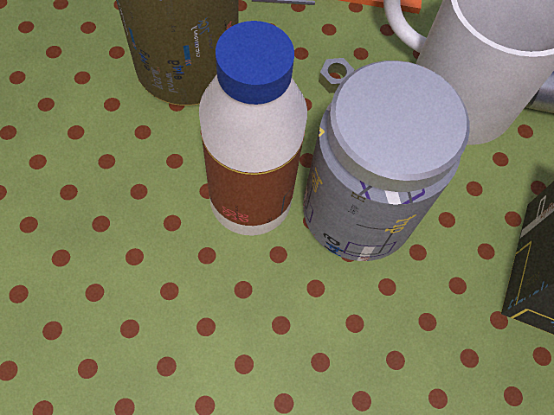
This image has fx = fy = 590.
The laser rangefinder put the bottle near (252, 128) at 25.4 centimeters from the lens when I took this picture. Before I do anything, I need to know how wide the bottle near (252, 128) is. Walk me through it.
Depth ≈ 25.4 cm, as given
Edges: (201, 127), (305, 127)
Span in the image = 305 - 201 = 104 px
Physical span = depth · span in the image / focal length = 25.4 · 104 / 590 = 4.5 cm
